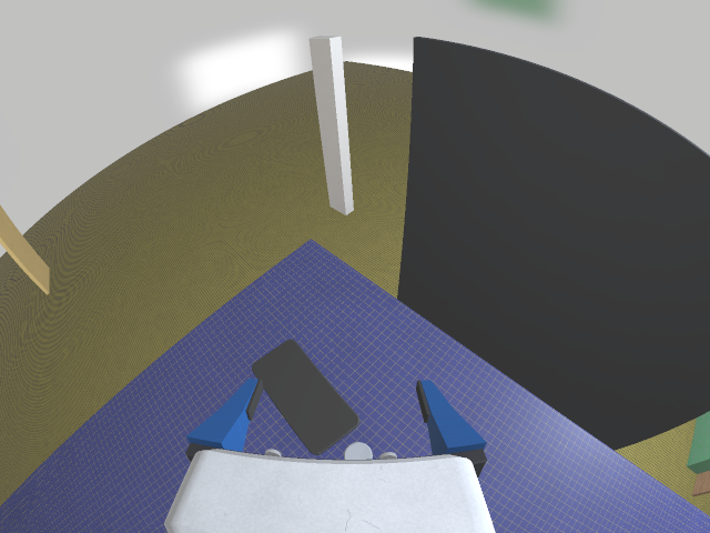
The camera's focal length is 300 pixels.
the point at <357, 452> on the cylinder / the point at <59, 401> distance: 210.1 cm.
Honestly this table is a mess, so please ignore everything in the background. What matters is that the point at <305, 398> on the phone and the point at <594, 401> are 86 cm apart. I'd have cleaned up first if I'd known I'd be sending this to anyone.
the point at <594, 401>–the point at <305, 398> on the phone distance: 86 cm.
